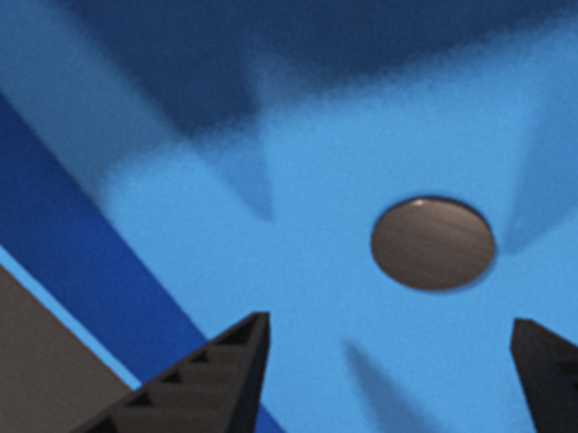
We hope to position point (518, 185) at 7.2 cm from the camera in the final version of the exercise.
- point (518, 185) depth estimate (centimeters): 9.1
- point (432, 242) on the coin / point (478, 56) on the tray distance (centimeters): 3.7
